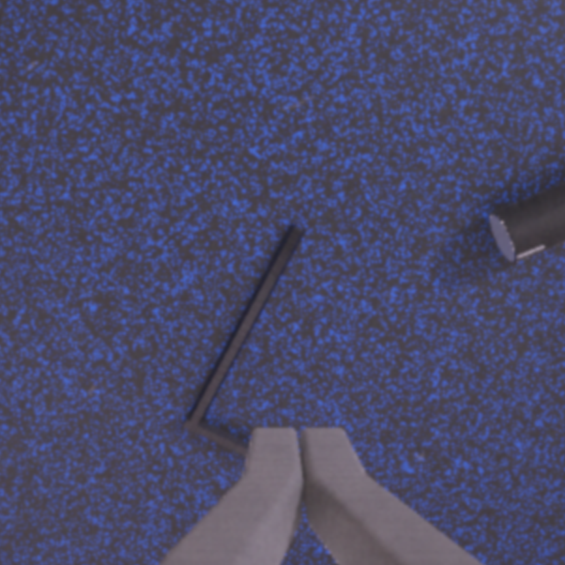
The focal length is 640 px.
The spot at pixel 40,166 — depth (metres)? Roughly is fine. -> The distance from the camera to the spot at pixel 40,166 is 0.21 metres.
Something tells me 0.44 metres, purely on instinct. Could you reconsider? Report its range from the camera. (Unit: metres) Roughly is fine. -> The distance between the lens and the spot at pixel 40,166 is 0.21 metres.
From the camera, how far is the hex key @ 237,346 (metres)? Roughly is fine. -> The depth of the hex key @ 237,346 is 0.22 metres.
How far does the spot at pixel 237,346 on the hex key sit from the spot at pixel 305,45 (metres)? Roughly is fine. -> Measured in 3D, the distance from the spot at pixel 237,346 on the hex key to the spot at pixel 305,45 is 0.1 metres.
